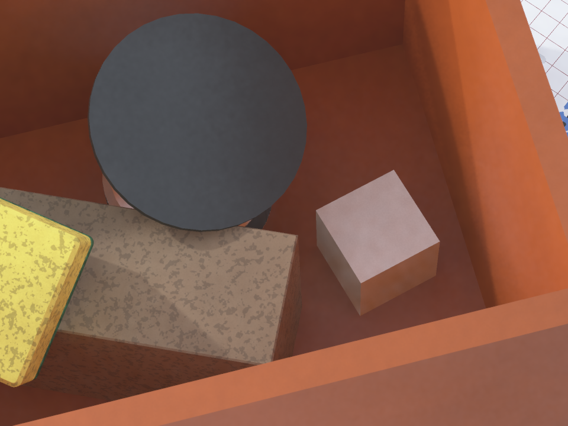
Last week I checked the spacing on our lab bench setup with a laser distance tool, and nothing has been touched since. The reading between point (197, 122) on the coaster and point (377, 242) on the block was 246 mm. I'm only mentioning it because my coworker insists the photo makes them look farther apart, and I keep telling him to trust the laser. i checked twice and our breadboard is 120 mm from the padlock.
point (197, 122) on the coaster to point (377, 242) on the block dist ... 246 mm.
